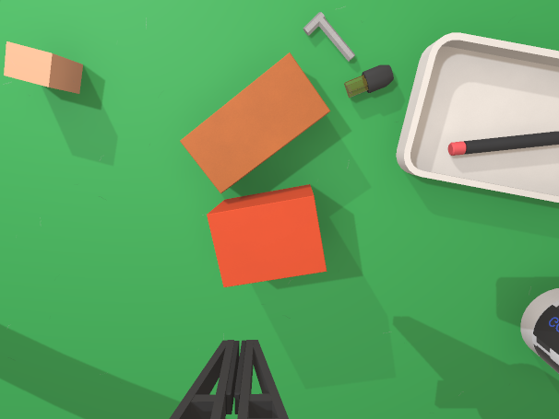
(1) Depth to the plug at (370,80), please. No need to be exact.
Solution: 10 in
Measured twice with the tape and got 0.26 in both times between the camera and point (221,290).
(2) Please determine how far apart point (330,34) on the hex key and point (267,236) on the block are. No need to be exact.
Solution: 6 in
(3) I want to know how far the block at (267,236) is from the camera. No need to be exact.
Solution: 9 in
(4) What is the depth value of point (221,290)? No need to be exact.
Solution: Roughly 12 in. The 0.26 in figure must have the wrong number or unit.
